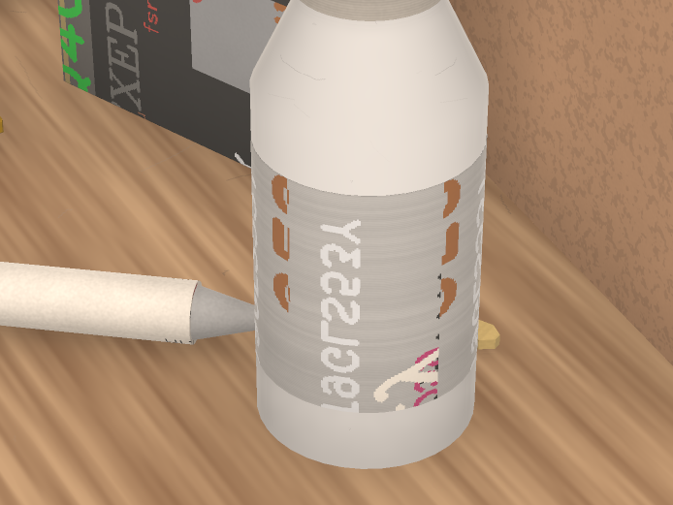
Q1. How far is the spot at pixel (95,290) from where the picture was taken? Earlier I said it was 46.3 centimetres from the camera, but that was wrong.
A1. The distance between the lens and the spot at pixel (95,290) is 49.3 centimetres.

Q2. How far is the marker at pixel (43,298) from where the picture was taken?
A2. The marker at pixel (43,298) has a depth from the camera of 49.4 centimetres.

